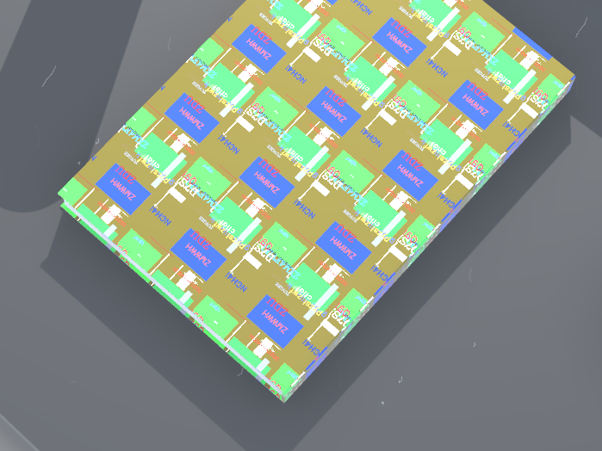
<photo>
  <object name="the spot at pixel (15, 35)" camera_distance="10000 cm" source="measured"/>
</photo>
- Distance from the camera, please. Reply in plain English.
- About 119.3 cm, going by the photo. Is 10000 cm a typo?
